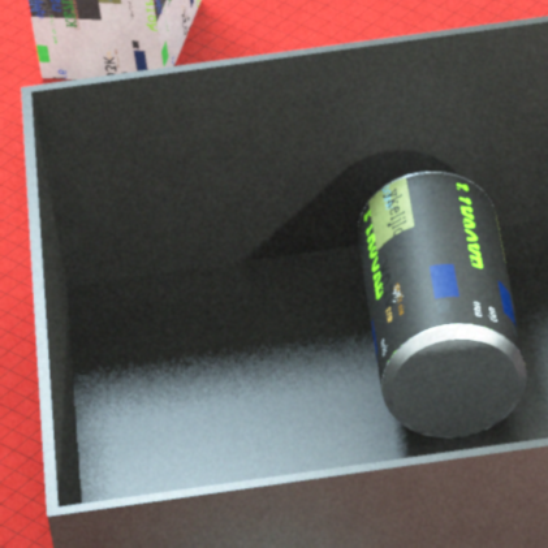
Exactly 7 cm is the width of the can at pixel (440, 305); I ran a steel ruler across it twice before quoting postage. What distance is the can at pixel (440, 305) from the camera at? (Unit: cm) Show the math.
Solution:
True span = 7.0 cm (from the question)
Endpoints: (370, 318), (511, 291)
Span in pixels = sqrt((511 - 370)**2 + (318 - 291)**2) = 144 px
Focal length ~ 4450 px
Distance = focal length * true span / span in pixels = 4450 * 7.0 / 144 = 216.3 cm
